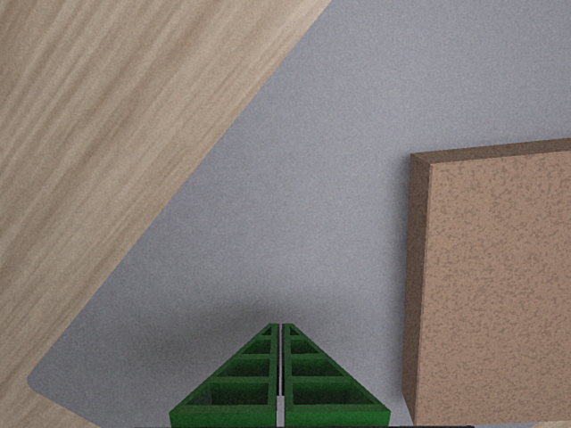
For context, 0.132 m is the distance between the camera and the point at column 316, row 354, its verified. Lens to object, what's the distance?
0.132 m
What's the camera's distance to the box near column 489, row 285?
0.155 m
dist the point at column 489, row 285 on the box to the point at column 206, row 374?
0.182 m
